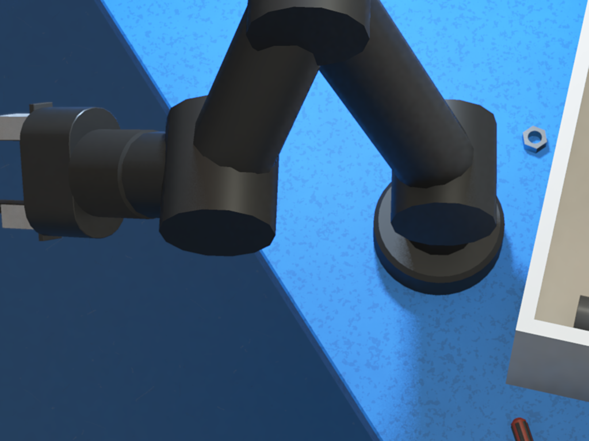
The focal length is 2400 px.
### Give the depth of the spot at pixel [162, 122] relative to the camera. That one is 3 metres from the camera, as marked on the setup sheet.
3 metres.

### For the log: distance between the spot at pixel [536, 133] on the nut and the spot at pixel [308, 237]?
~0.2 metres.

